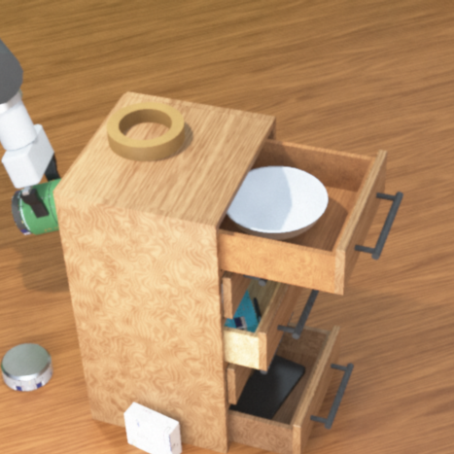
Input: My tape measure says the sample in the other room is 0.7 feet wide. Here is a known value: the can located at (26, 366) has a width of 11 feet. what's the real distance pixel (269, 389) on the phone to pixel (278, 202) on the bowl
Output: ~1.2 feet
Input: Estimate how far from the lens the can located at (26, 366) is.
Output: ~6.3 feet
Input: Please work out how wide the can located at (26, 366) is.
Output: 11 feet can't be right. It looks like about 0.3 feet.
